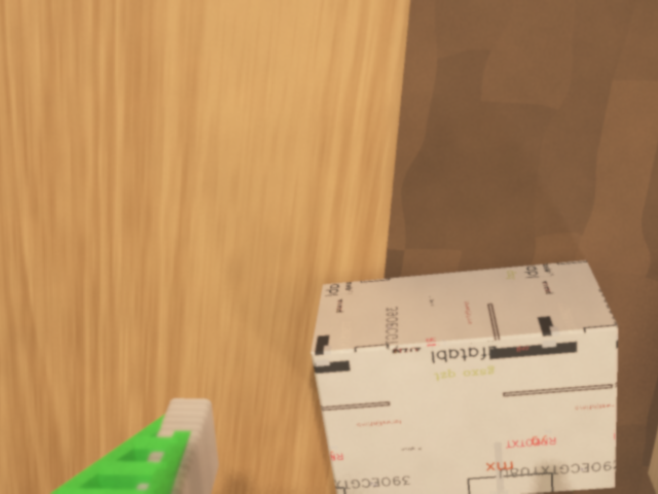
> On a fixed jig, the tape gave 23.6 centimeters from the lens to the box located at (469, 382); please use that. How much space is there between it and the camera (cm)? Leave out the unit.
23.6
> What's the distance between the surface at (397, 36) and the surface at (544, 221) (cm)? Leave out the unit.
7.9
